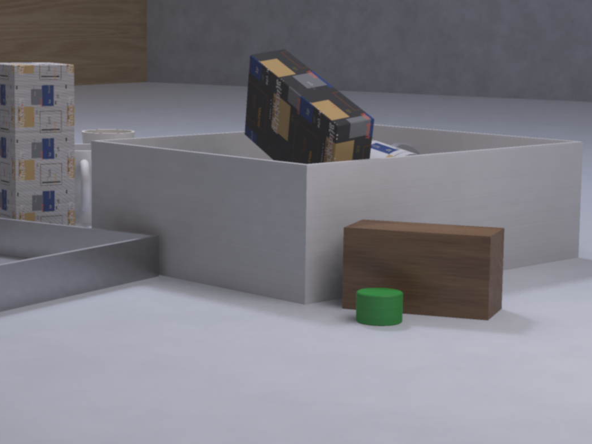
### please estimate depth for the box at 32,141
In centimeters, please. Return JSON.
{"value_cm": 166.6}

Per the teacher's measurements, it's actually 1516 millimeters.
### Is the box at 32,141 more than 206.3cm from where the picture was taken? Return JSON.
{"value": false}

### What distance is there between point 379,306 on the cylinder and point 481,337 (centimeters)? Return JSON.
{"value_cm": 8}

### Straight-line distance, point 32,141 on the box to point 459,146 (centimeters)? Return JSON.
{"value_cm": 42.5}

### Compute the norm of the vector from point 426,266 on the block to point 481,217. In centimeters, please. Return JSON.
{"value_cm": 19.8}

